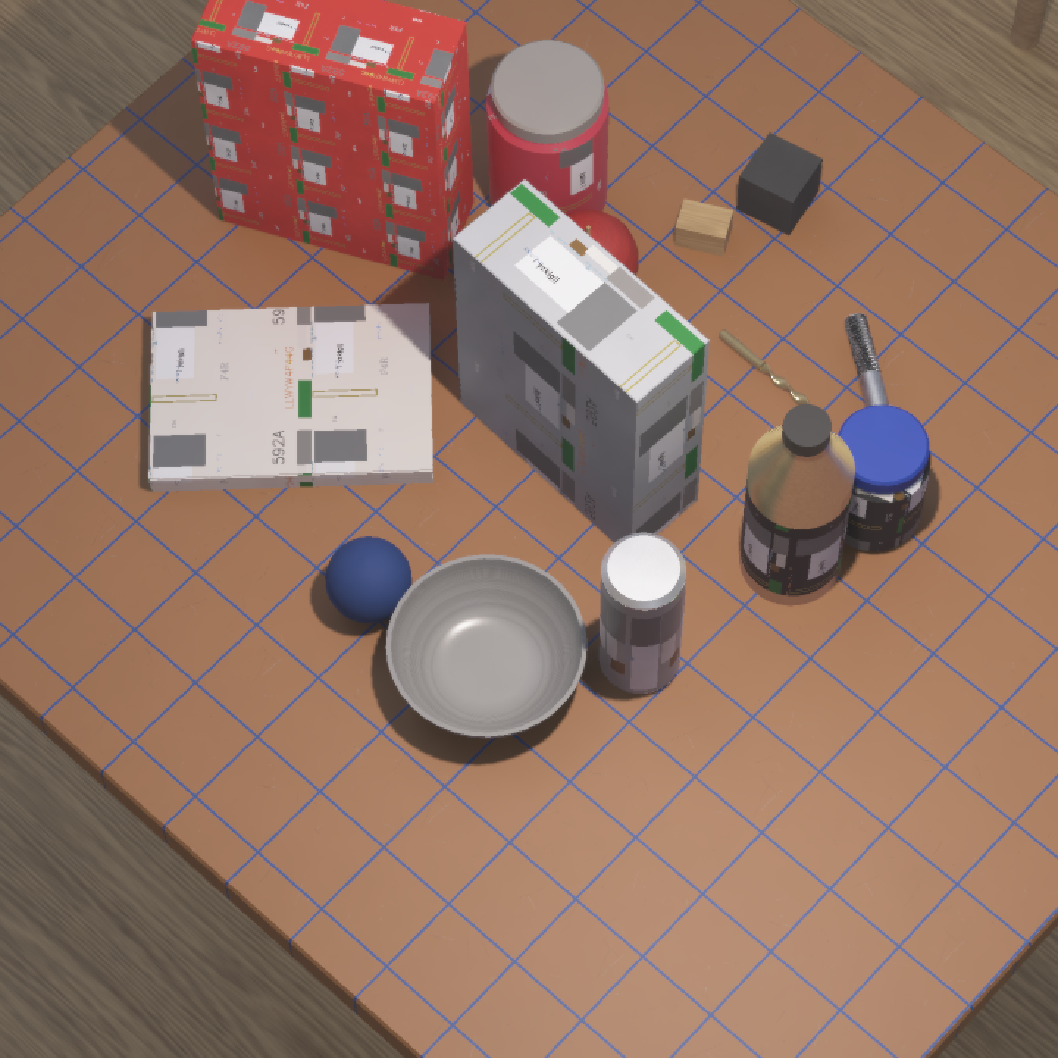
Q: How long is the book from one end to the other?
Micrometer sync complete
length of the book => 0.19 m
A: 0.19 m
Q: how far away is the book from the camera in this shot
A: 2.39 m
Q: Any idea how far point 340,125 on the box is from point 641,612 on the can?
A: 0.39 m
